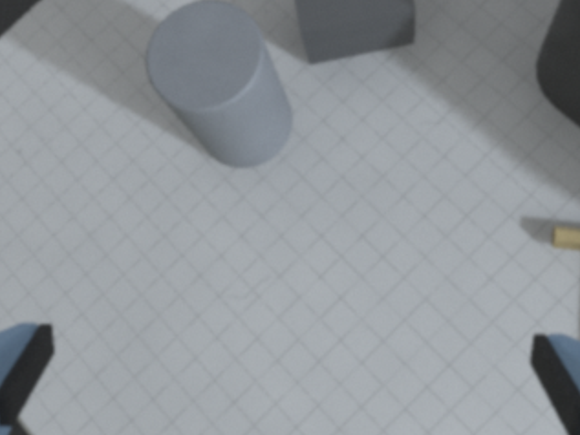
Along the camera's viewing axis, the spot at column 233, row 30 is 21.1 centimeters out.
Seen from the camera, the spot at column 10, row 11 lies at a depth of 125.2 centimeters.
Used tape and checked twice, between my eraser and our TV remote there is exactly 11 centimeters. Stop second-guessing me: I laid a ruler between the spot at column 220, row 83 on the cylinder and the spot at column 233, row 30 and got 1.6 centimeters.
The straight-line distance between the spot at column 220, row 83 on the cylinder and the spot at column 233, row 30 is 1.6 centimeters.
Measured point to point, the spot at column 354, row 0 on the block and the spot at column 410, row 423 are 13.4 centimeters apart.
